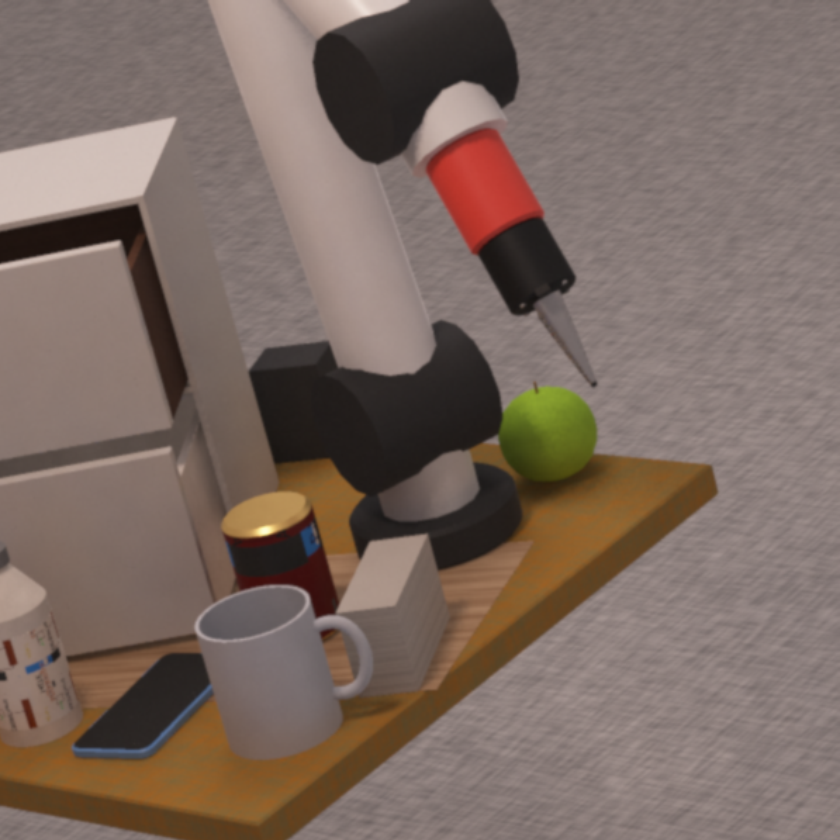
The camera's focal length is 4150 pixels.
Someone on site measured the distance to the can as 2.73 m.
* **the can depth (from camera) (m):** 2.73
